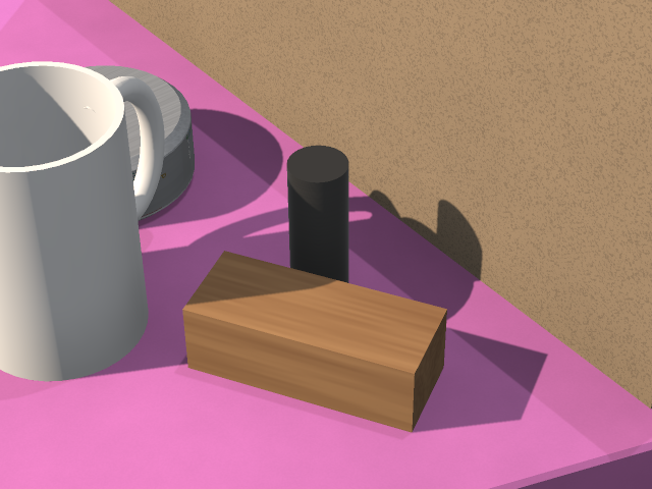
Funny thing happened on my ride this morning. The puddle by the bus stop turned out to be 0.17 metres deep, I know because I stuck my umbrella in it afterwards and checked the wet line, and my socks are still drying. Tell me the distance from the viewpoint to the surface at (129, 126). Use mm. 646 mm
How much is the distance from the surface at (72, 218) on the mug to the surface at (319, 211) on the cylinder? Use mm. 101 mm
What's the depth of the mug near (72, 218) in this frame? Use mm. 529 mm
